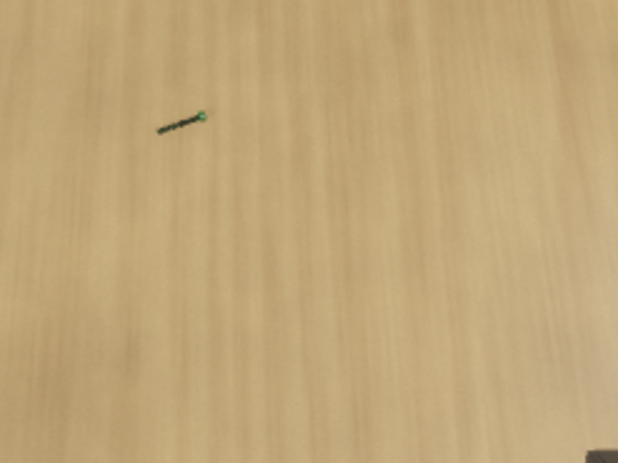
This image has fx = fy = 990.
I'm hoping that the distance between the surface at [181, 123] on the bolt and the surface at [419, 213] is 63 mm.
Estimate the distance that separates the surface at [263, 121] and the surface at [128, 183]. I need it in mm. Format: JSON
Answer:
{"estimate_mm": 61}
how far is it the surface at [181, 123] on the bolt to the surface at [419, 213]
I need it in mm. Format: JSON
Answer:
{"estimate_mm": 101}
